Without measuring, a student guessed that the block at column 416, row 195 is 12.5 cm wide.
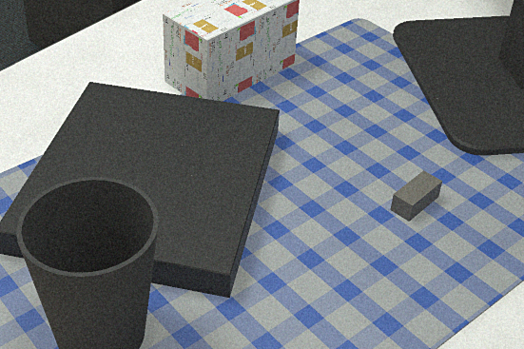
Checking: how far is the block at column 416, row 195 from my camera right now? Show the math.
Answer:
True size ≈ 2.4 cm
Endpoints: (406, 183), (425, 207)
Apparent size = √((425 - 406)² + (207 - 183)²) = 31 px
Focal length ≈ 810 px
Distance from the camera = focal length × true size / apparent size = 810 × 2.4 / 31 = 62.7 cm
